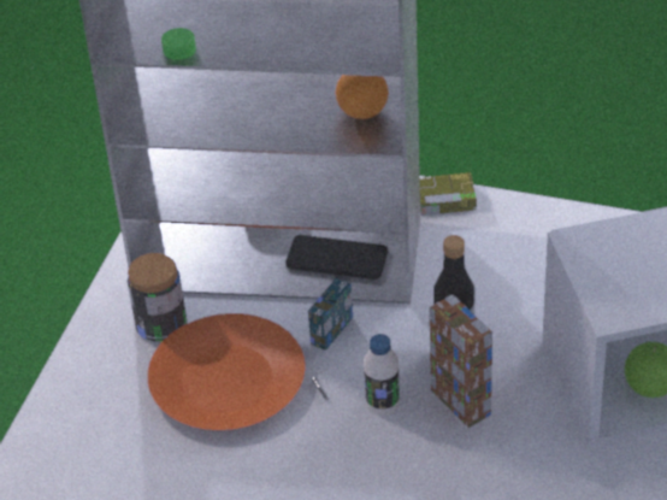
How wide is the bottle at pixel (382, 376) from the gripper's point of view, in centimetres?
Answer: 5 cm.
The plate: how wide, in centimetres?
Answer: 23 cm.
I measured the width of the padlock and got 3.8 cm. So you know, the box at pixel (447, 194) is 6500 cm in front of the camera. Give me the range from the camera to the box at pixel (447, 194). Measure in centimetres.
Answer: I think there's been a mix-up: it looks like 283 cm, not 6500 cm.
